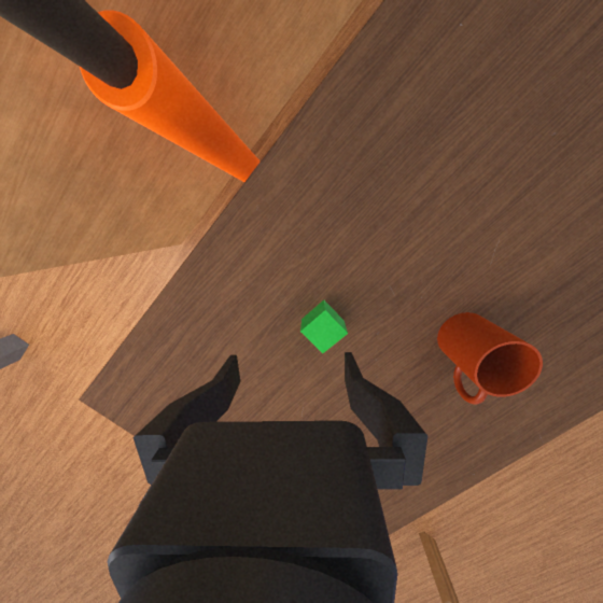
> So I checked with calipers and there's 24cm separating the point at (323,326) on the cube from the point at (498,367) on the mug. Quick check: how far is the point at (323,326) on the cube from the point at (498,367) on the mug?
Straight line: 24cm.
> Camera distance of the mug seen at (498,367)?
33cm.
